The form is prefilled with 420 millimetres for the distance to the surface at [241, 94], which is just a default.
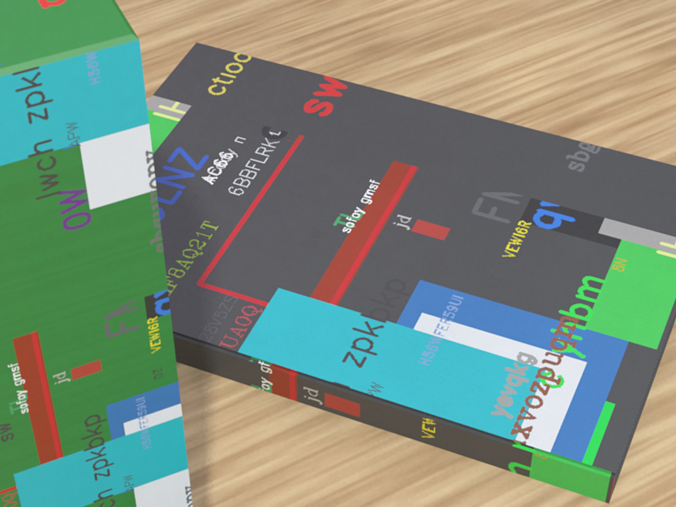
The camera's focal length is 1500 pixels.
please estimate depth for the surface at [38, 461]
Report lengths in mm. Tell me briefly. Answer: About 287 millimetres.
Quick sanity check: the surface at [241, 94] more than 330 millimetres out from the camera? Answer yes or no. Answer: Yes.
